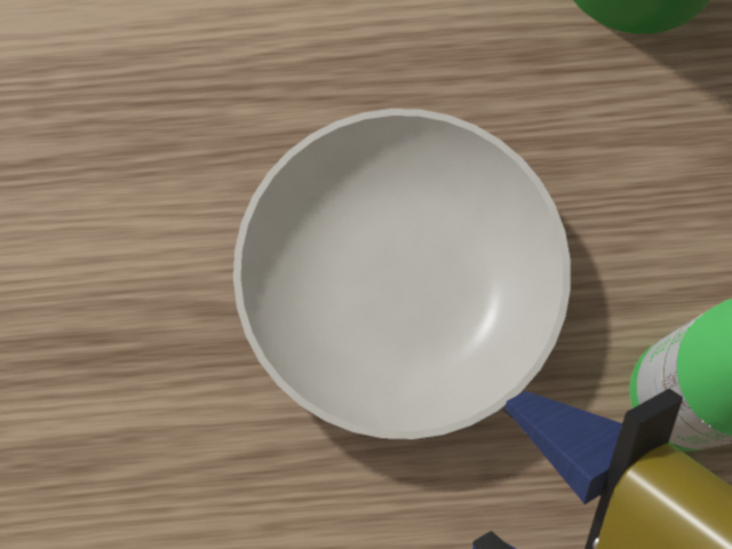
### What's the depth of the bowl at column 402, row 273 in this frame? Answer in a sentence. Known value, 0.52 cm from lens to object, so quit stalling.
About 0.52 meters, going by the photo. Is 0.52 cm a typo?

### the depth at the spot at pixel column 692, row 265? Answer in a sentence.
The spot at pixel column 692, row 265 sits about 0.53 meters away.

